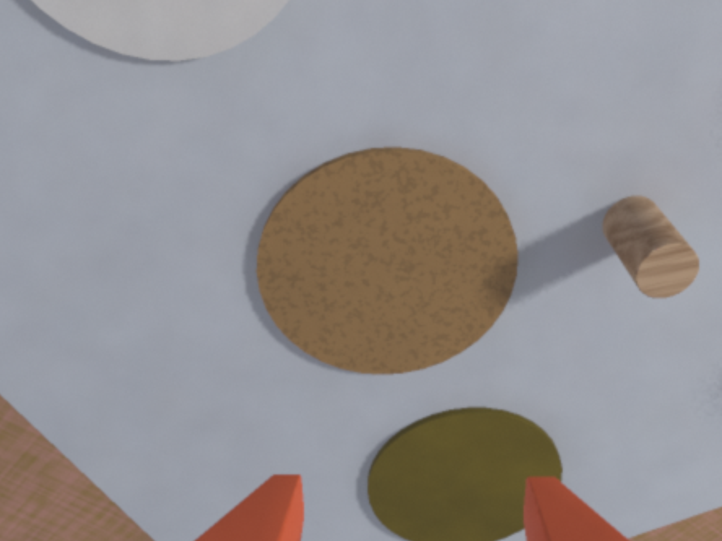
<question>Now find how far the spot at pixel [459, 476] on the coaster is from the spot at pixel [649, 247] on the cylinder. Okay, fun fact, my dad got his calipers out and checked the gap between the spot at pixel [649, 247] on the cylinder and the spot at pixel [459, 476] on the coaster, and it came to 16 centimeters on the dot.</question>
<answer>16 centimeters, as you mentioned.</answer>
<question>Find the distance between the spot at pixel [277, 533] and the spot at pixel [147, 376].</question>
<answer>20.3 centimeters</answer>
